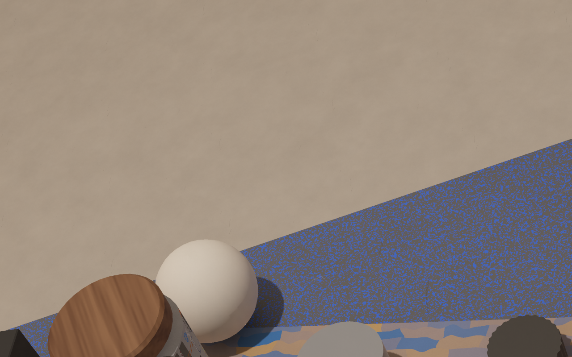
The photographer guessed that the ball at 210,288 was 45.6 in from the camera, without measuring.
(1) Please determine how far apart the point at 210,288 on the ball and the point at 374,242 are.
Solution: 4.9 in
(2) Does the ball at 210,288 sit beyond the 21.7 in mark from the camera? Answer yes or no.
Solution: yes
